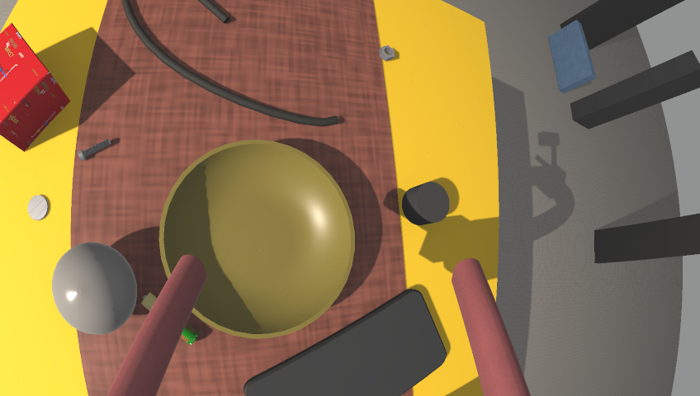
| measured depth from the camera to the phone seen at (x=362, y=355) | 0.251 m |
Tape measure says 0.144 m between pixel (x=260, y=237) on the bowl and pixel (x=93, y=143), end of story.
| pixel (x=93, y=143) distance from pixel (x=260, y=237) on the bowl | 0.144 m |
